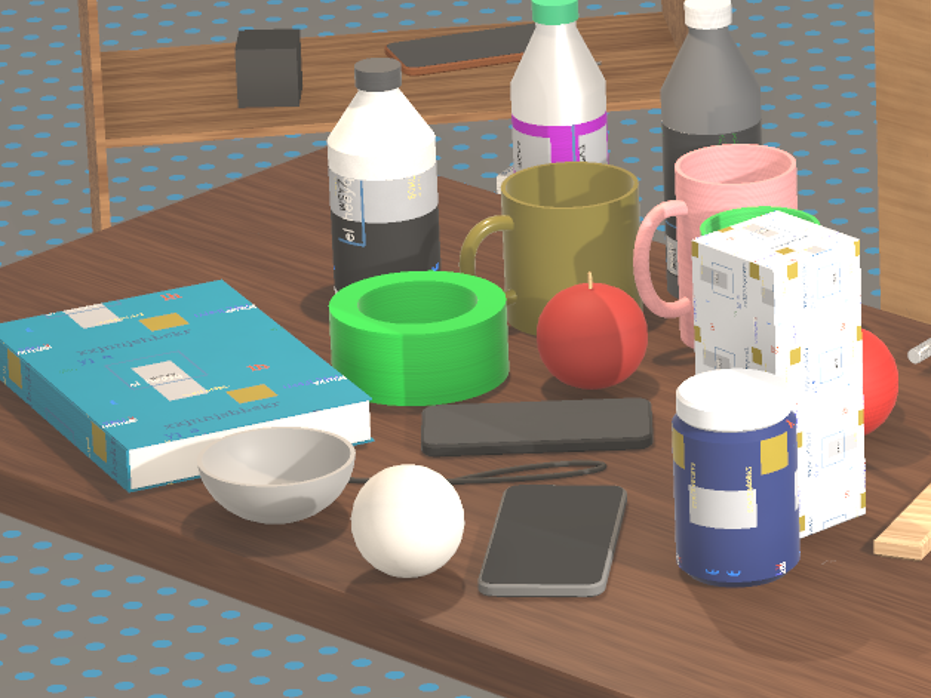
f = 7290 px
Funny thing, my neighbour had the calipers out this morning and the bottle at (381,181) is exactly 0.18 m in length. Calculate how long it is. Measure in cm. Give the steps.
True size = 18.0 cm, as given
No estimate is needed, so the answer is 18.0 cm.
